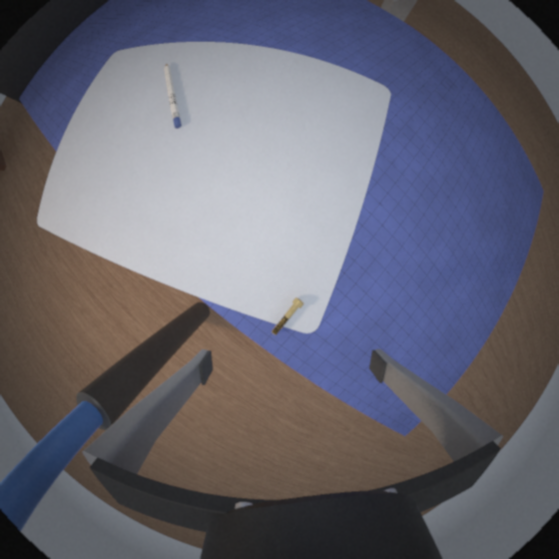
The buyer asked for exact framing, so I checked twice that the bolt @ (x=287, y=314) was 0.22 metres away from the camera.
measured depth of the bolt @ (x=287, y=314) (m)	0.22
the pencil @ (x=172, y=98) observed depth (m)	0.18
